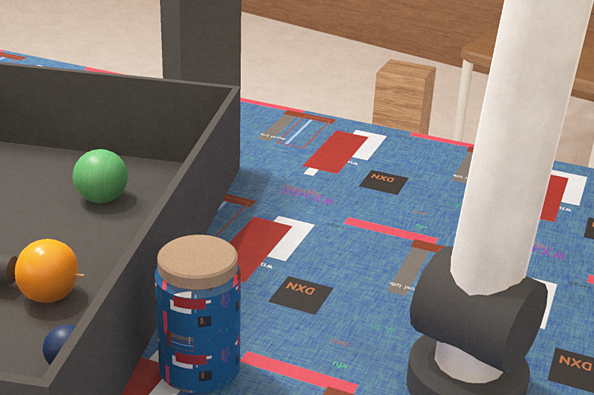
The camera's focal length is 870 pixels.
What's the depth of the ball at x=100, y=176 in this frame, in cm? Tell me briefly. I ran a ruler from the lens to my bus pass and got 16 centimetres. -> The camera is 105.1 centimetres from the ball at x=100, y=176.
